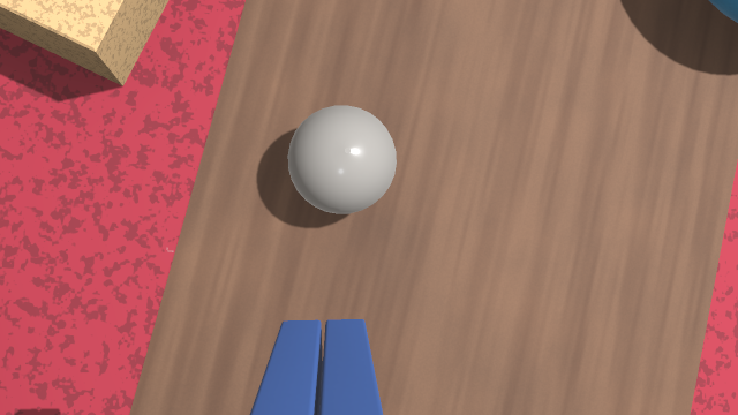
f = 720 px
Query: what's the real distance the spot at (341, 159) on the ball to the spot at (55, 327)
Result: 12.4 centimeters
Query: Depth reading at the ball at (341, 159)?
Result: 24.4 centimeters
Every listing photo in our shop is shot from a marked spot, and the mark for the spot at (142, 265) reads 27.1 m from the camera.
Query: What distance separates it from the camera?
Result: That 27.1 m doesn't fit this picture. I'd estimate 27.1 centimeters.
